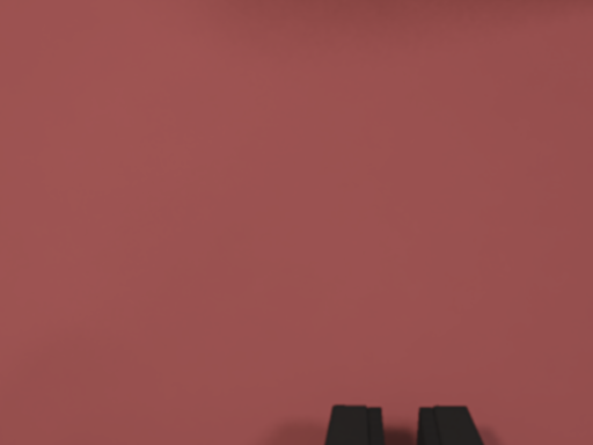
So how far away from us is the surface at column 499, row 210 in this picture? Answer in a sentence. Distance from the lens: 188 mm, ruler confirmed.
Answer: The depth of the surface at column 499, row 210 is 188 mm.
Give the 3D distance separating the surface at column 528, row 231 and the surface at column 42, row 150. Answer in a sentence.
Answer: A straight line from the surface at column 528, row 231 to the surface at column 42, row 150 would be 147 mm long.
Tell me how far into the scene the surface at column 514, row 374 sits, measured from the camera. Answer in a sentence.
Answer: Seen from the camera, the surface at column 514, row 374 lies at a depth of 165 mm.
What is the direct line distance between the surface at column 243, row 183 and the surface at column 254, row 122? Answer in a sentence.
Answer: The straight-line distance between the surface at column 243, row 183 and the surface at column 254, row 122 is 22 mm.
